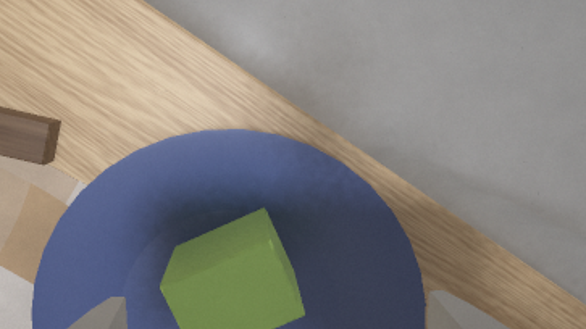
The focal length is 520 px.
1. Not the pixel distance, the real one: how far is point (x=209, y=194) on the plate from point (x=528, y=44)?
about 96.3 cm
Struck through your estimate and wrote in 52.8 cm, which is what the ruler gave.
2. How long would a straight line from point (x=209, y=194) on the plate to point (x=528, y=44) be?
52.8 cm
